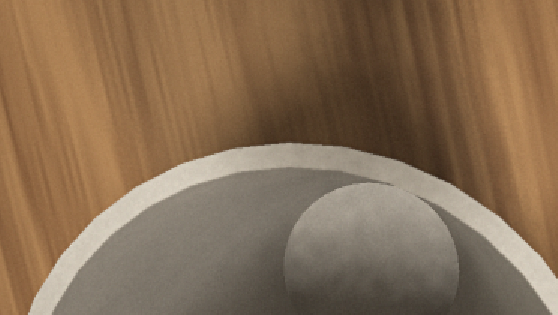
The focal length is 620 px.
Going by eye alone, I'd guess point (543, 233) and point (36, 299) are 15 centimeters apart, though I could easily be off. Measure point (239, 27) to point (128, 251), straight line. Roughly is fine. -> Just about 10 centimeters.
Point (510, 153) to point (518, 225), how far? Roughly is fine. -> Approximately 2 centimeters.
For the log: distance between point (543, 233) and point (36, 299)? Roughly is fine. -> Roughly 13 centimeters in a straight line.
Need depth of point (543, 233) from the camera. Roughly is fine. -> That's 17 centimeters.
